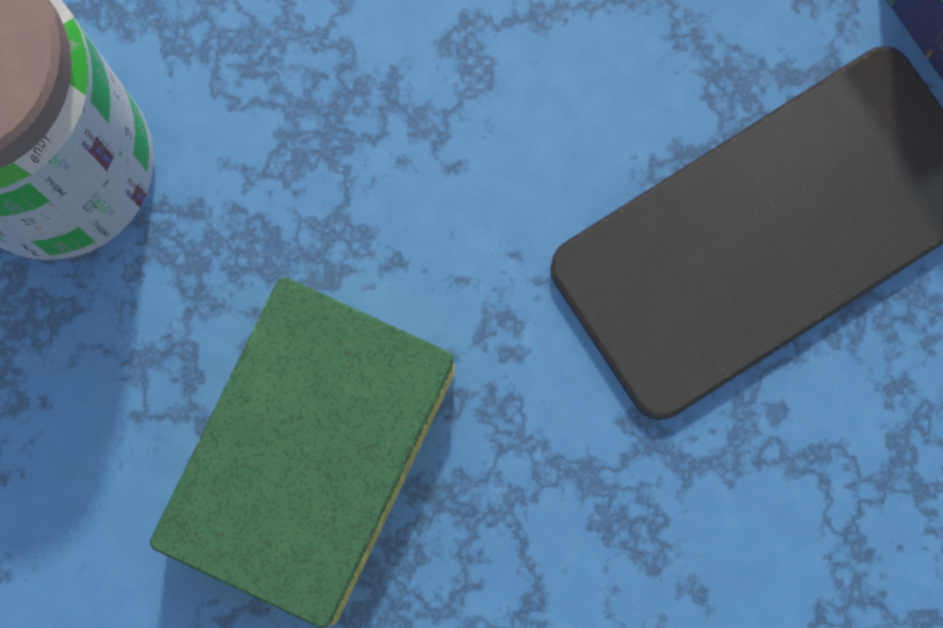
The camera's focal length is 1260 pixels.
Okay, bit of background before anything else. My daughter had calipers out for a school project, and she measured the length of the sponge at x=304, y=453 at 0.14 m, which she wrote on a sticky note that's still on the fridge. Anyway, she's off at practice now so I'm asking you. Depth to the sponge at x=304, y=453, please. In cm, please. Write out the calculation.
Actual size ~ 14.0 cm, as given
Opposite edges: (239, 589), (369, 315)
Size in the image = sqrt((369 - 239)**2 + (589 - 315)**2) = 303 px
Depth = focal length * actual size / size in the image = 1260 * 14.0 / 303 = 58.2 cm
